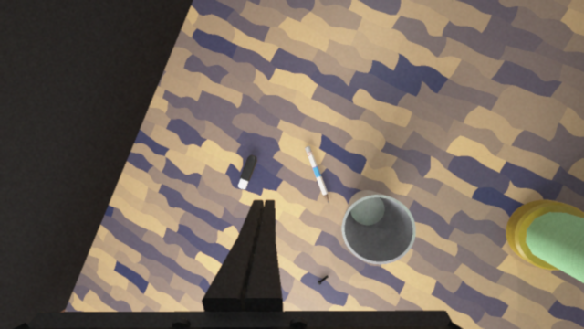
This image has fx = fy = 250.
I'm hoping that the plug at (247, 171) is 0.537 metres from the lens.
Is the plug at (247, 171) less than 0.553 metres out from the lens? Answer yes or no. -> Yes
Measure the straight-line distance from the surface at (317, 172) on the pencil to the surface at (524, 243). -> Approximately 0.288 metres
